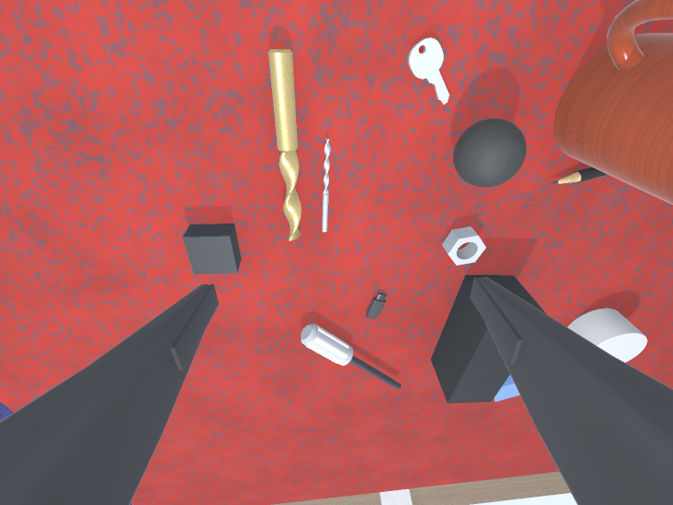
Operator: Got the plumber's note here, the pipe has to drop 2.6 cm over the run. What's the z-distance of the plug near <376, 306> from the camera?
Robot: 27.6 cm
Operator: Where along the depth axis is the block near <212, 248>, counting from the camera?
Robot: 21.4 cm
